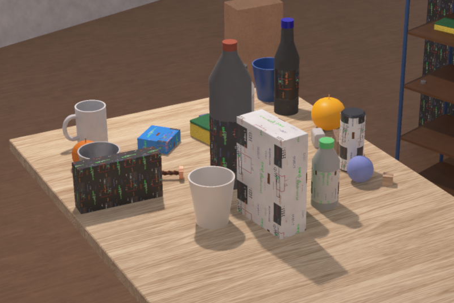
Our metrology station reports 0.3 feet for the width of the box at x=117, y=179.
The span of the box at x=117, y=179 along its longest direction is 0.5 feet.
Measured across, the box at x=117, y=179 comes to 0.3 feet.
